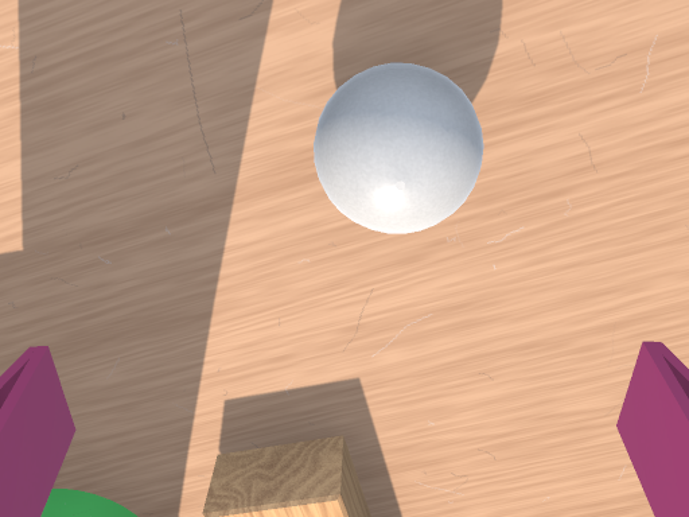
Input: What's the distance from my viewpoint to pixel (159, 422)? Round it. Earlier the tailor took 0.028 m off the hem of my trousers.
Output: Pixel (159, 422) has a depth from the camera of 0.24 m.
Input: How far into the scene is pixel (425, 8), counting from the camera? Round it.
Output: The range from the camera to pixel (425, 8) is 0.16 m.
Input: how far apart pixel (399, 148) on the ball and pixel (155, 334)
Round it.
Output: The 3D distance between pixel (399, 148) on the ball and pixel (155, 334) comes to 0.12 m.
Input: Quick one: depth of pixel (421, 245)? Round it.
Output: Pixel (421, 245) is at a depth of 0.2 m.
